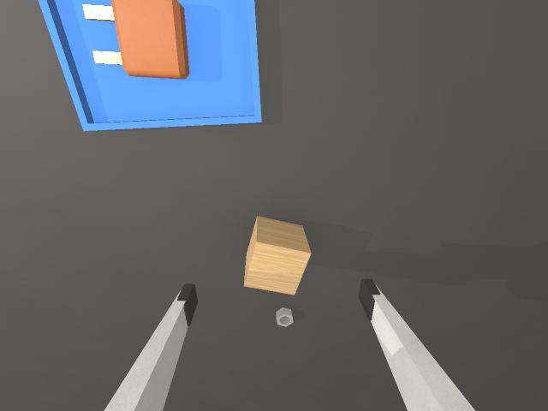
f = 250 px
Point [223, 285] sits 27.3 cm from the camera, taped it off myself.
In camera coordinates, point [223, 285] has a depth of 27.3 cm.
